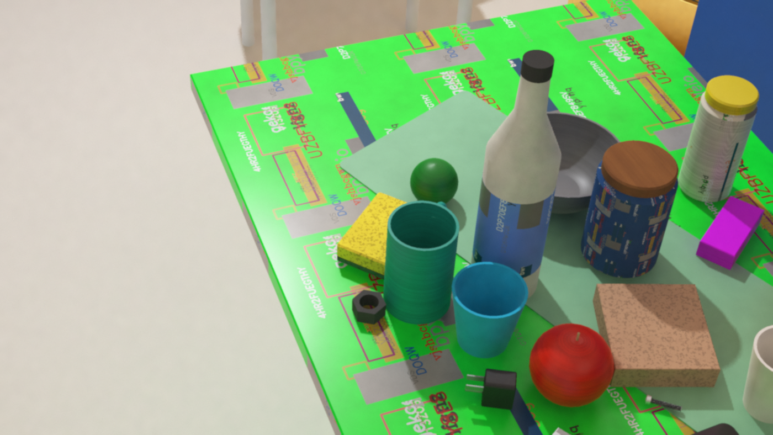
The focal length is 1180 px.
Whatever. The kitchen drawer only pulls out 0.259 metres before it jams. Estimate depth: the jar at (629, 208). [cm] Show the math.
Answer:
Physical size ~ 15.4 cm
Endpoints: (609, 275), (647, 142)
Apparent size = sqrt((647 - 609)**2 + (275 - 142)**2) = 138 px
Depth = focal length * physical size / apparent size = 1180 * 15.4 / 138 = 131.7 cm
